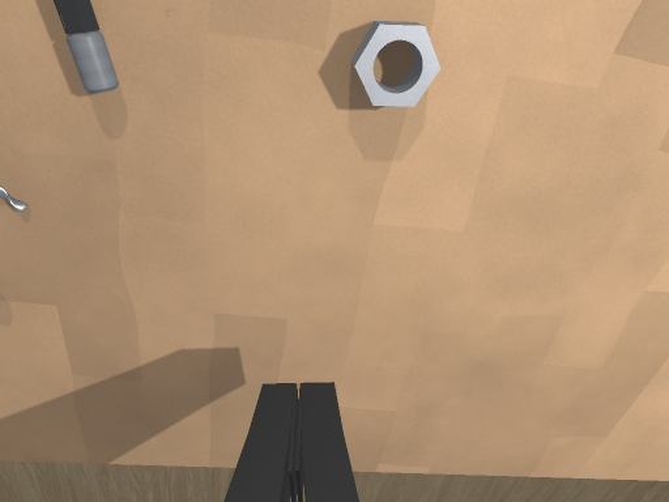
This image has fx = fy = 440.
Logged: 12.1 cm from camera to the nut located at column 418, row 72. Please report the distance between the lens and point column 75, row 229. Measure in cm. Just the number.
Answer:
14.9
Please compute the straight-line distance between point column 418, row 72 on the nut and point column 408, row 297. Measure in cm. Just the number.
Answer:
8.6
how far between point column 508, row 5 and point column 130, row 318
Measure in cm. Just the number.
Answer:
16.6
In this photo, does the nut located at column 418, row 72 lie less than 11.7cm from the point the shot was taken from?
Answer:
no
